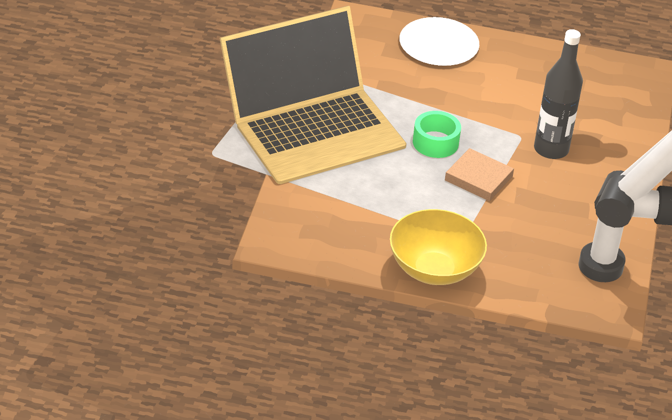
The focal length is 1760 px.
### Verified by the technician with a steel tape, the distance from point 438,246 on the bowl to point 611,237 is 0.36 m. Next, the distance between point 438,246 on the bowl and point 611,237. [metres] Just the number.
0.36

